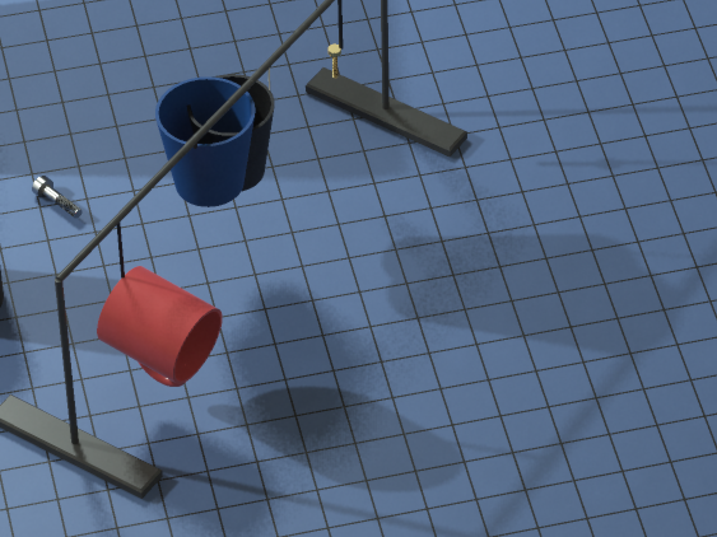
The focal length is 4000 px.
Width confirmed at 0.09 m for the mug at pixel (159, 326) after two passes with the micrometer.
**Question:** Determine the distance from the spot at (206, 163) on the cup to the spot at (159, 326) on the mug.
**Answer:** 0.2 m

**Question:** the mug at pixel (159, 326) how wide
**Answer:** 0.09 m

